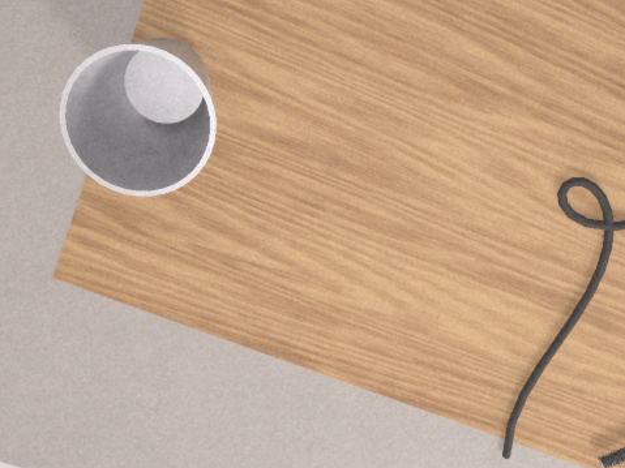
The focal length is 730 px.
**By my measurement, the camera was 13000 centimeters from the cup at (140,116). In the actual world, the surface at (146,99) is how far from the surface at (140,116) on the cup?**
1.2 centimeters

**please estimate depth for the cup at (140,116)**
It looks closer to 46.5 centimeters, so I'd double-check that 13000 centimeters.

